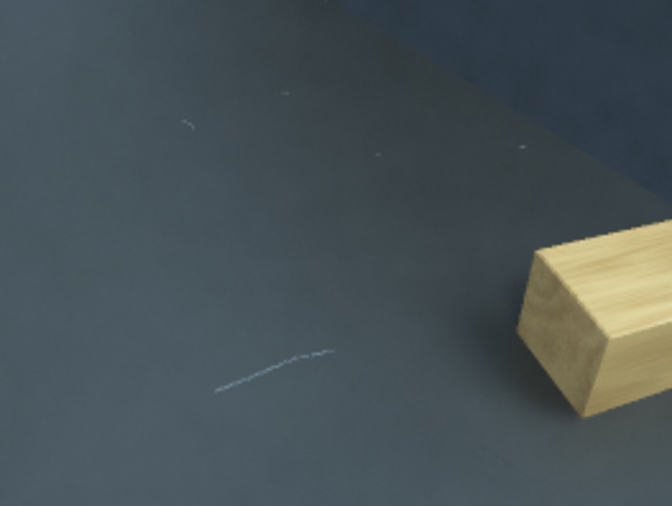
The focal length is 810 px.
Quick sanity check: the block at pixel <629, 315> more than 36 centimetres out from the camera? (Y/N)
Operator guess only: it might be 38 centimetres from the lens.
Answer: N
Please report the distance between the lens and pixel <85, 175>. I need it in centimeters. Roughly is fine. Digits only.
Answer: 44
